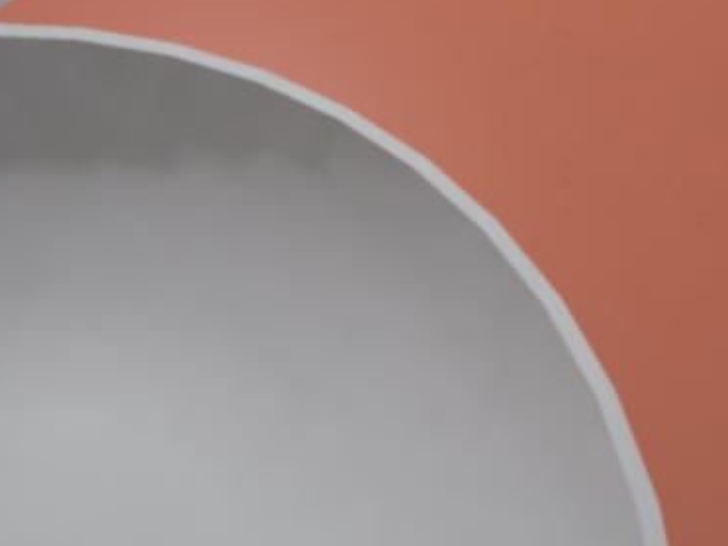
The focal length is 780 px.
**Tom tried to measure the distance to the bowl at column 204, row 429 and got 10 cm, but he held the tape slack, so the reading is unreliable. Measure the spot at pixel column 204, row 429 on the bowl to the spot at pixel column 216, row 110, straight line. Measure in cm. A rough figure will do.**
~6 cm

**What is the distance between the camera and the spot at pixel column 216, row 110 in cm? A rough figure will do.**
~14 cm

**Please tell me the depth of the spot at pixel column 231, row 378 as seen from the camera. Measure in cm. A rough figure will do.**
~14 cm

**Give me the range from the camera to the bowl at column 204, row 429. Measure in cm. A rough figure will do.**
~14 cm

